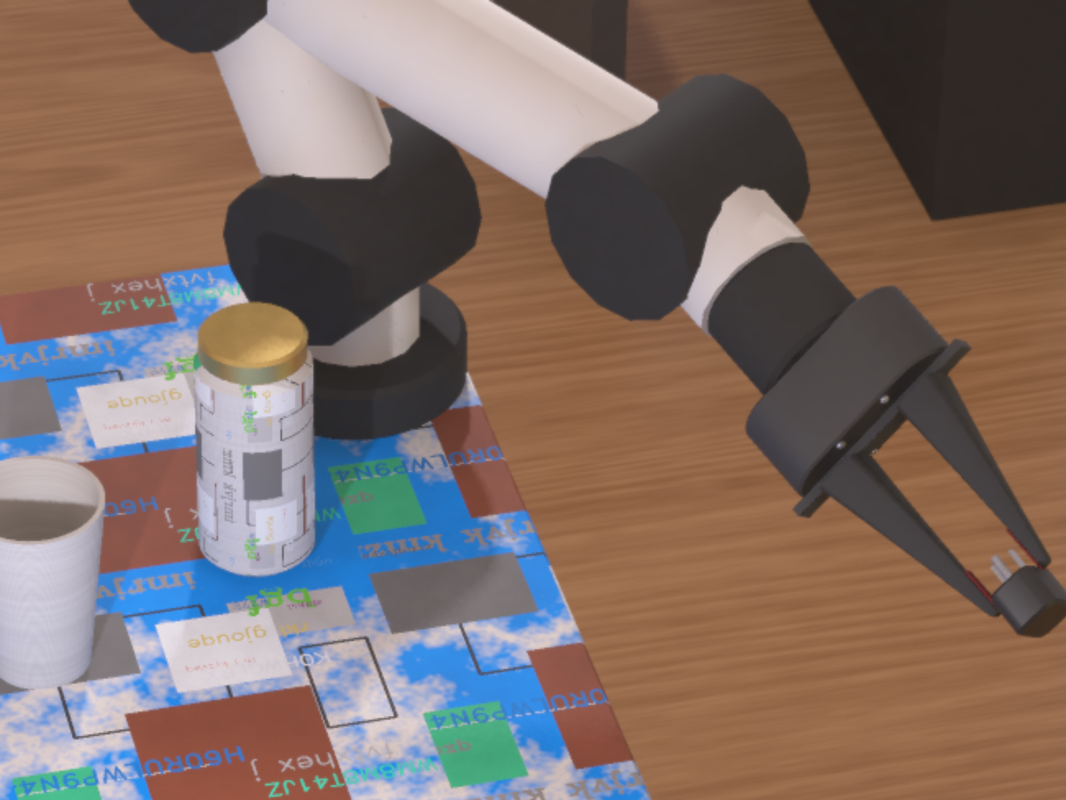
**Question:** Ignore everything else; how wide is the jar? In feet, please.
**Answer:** 0.2

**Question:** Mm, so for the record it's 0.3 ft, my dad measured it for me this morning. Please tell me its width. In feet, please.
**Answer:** 0.3

